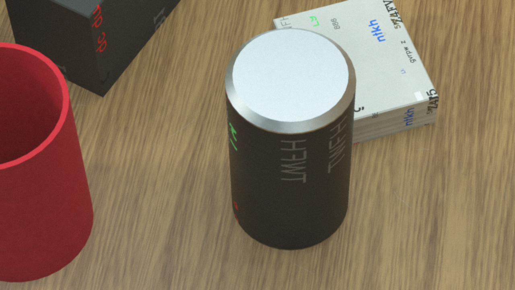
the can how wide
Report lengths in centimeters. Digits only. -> 6
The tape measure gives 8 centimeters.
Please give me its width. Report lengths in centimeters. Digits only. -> 8
